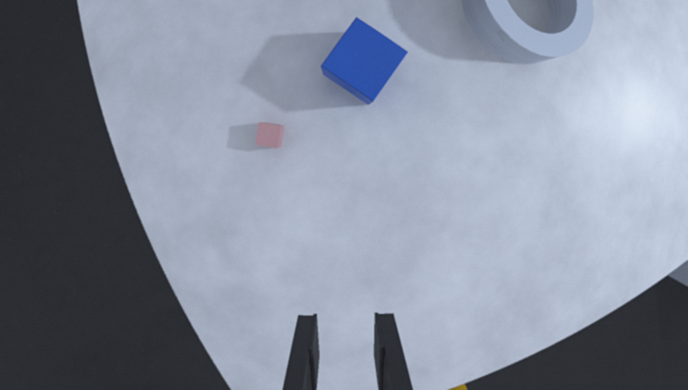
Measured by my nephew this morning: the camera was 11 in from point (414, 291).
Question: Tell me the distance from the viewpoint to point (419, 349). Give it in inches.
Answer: ~11.5 in

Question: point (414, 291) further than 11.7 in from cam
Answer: No

